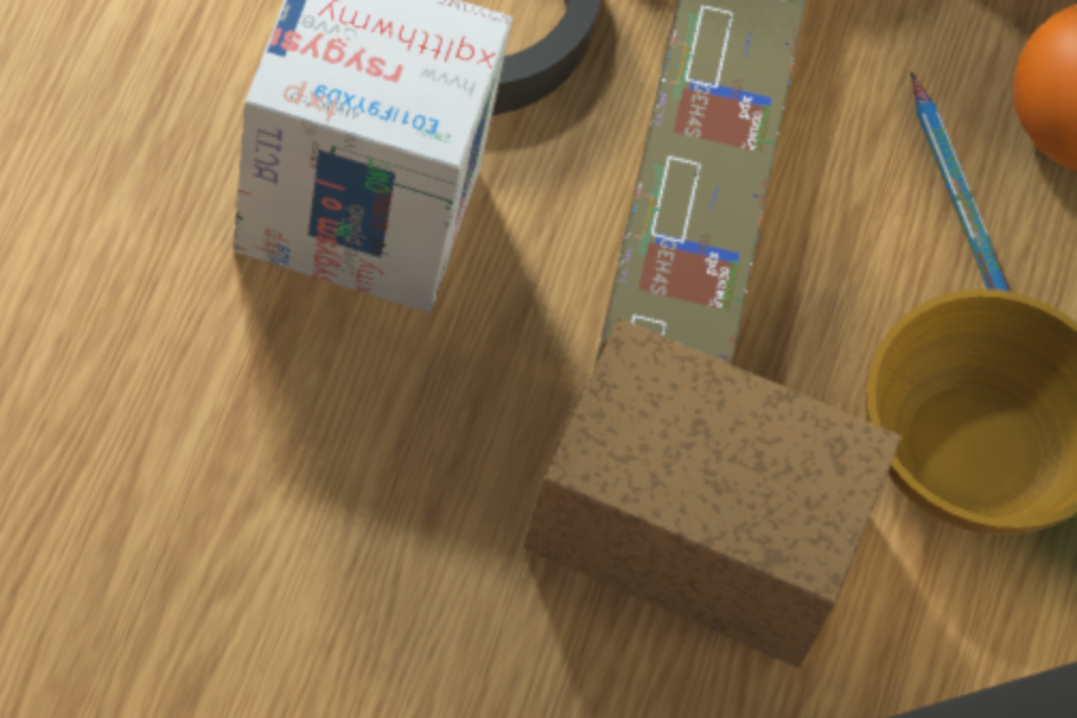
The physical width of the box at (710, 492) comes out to 10 cm.
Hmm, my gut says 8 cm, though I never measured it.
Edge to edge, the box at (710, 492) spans 10 cm.
